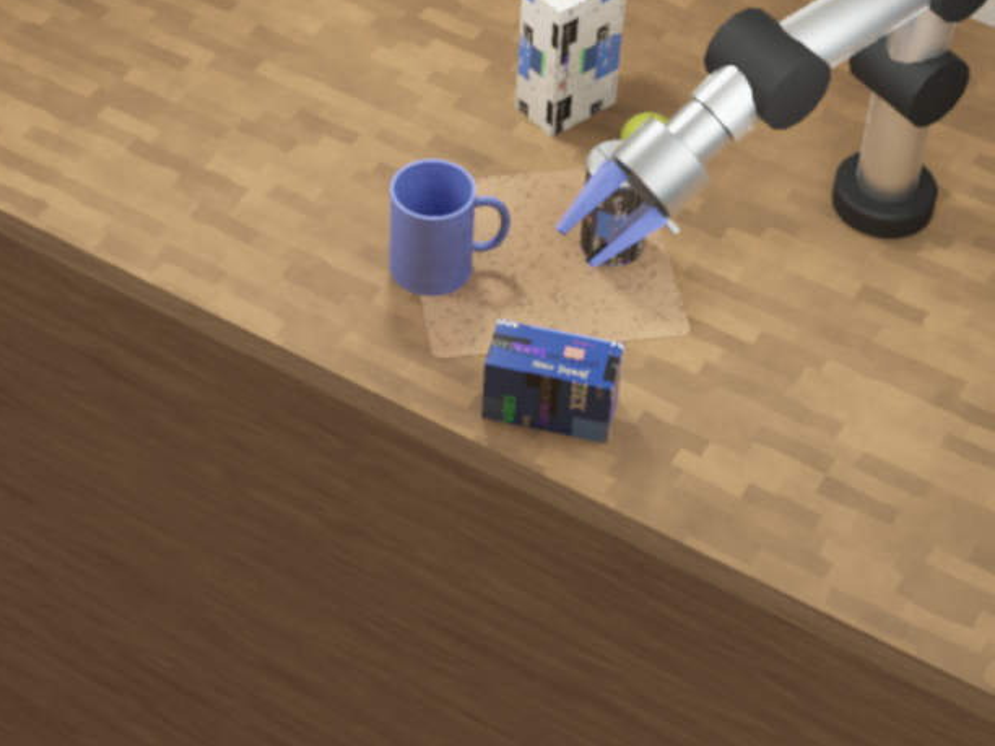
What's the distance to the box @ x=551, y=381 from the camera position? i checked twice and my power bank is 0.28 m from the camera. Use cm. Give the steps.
Actual size ~ 12.6 cm
Endpoints: (485, 368), (618, 394)
Size in the image = sqrt((618 - 485)**2 + (394 - 368)**2) = 136 px
Focal length ~ 2440 px
Distance = focal length * actual size / size in the image = 2440 * 12.6 / 136 = 226.1 cm
